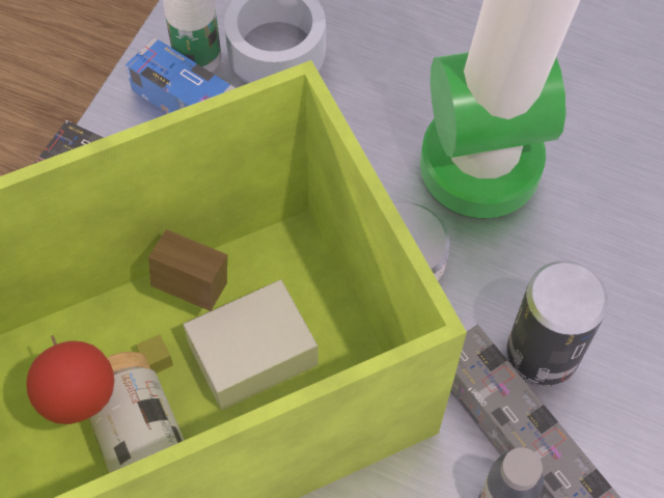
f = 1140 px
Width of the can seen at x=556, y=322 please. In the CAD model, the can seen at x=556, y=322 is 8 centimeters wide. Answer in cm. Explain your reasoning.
Real size ≈ 8.0 cm, as given
There's nothing to calculate: the width is 8.0 cm.
